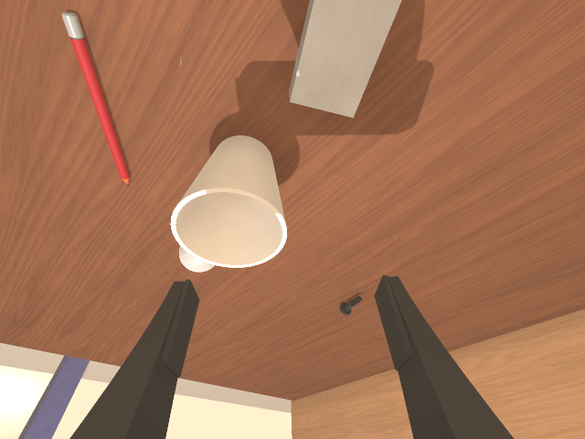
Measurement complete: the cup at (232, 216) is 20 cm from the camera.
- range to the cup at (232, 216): 20 cm.
